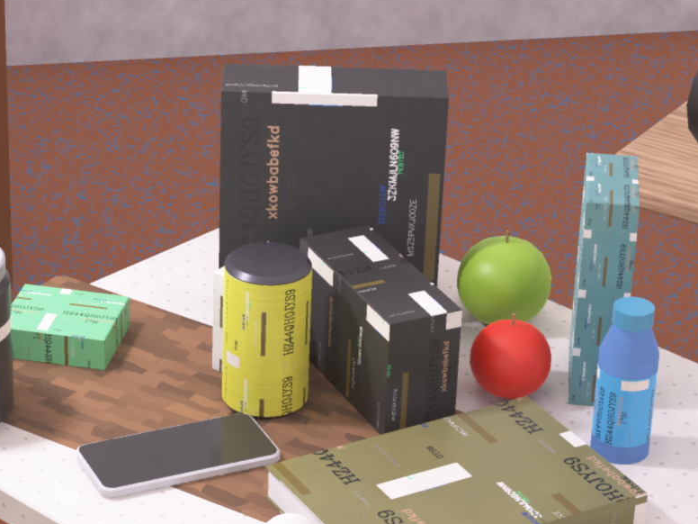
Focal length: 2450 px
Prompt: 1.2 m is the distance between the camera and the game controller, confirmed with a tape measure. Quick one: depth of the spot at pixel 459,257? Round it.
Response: 3.7 m.

